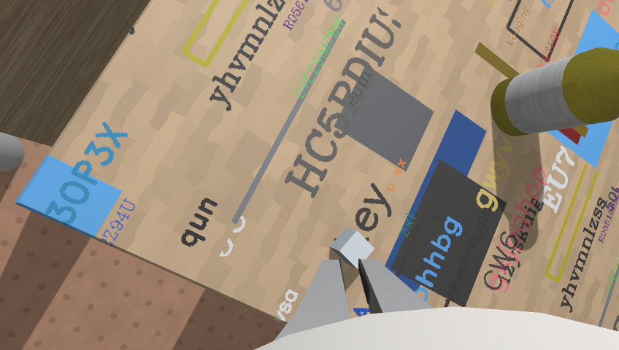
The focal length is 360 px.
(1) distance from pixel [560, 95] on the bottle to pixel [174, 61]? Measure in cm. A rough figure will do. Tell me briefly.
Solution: approx 26 centimetres
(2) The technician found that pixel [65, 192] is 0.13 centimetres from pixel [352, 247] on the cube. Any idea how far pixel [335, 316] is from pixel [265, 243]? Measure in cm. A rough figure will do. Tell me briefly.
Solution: Close to 17 centimetres.
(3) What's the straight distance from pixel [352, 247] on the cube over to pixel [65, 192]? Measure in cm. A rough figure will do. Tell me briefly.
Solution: That 0.13 centimetres doesn't fit this picture. I'd estimate 18 centimetres.
